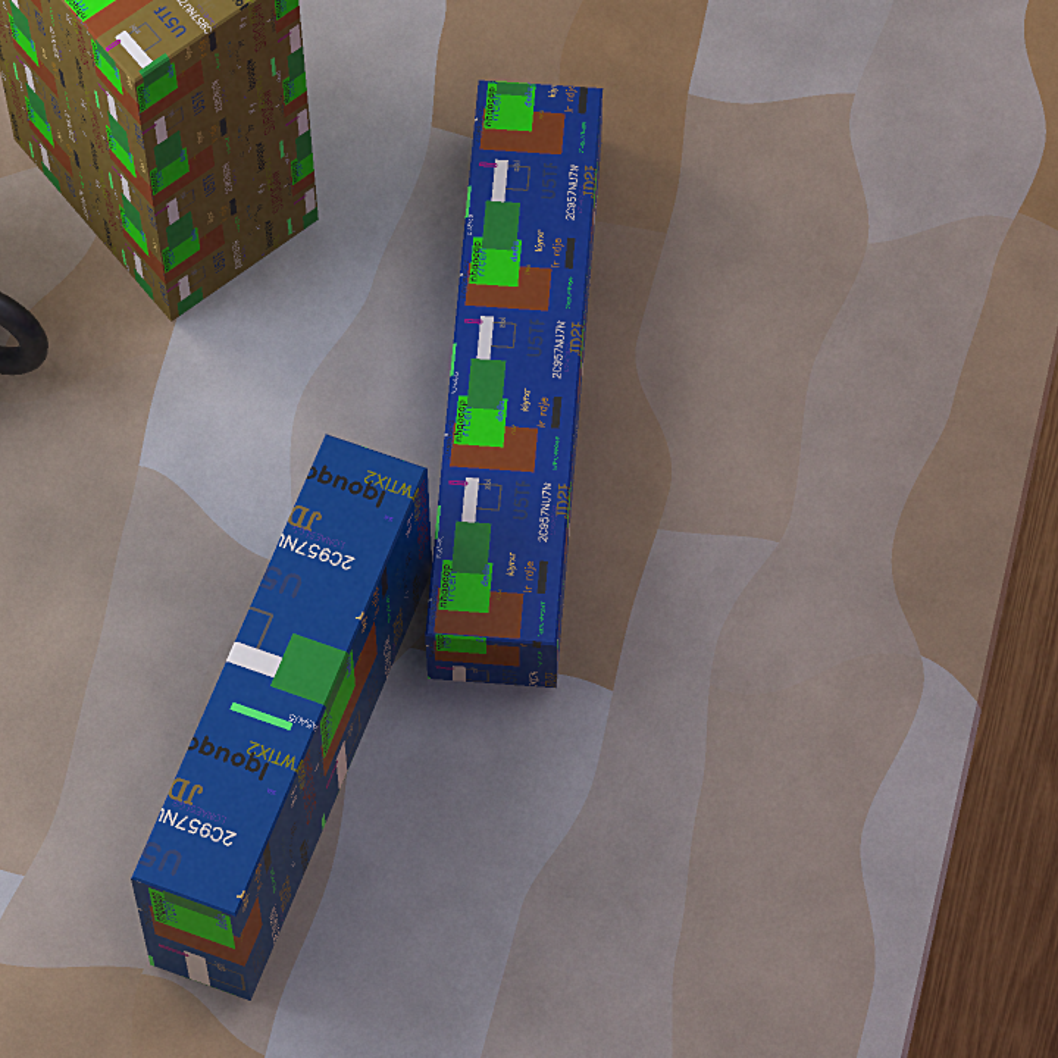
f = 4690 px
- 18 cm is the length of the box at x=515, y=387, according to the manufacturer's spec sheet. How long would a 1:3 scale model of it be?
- 6 cm.
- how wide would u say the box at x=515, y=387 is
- Roughly 4 cm.
